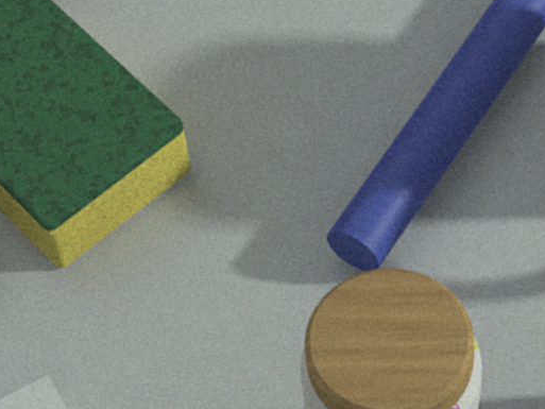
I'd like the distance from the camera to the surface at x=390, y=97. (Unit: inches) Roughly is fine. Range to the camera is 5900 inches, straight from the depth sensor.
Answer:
About 39 inches, going by the photo. Is 5900 inches a typo?
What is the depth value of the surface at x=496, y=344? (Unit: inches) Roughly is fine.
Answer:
36 inches
